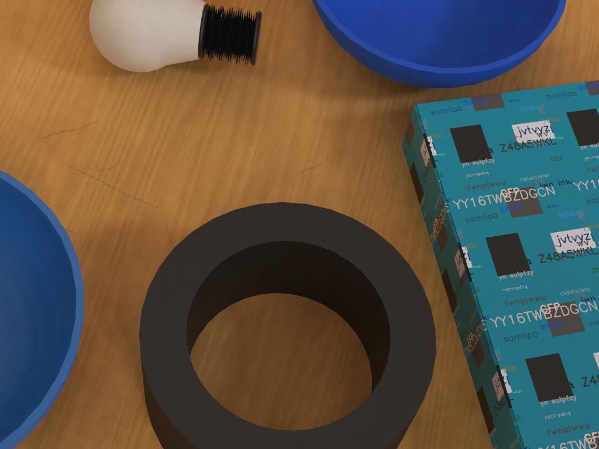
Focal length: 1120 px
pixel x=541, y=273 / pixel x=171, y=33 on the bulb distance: 0.191 m.
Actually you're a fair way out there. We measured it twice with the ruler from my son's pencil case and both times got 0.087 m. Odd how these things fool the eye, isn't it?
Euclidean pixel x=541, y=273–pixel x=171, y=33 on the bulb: 0.087 m.
